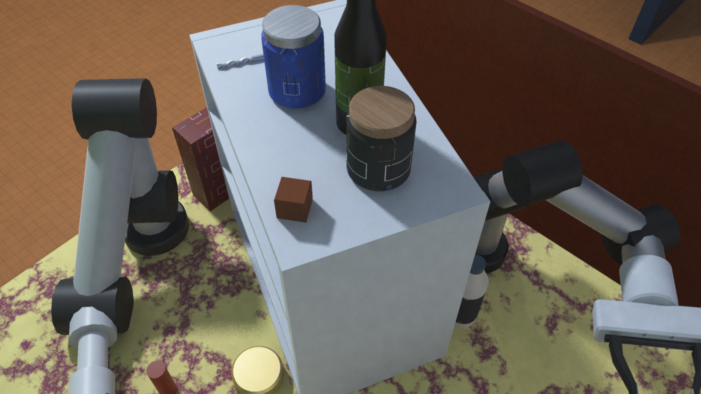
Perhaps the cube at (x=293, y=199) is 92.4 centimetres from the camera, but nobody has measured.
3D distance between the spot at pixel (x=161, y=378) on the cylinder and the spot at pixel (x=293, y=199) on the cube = 45.7 centimetres
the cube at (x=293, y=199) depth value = 69.9 centimetres
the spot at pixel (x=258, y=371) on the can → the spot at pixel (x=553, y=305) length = 54.3 centimetres
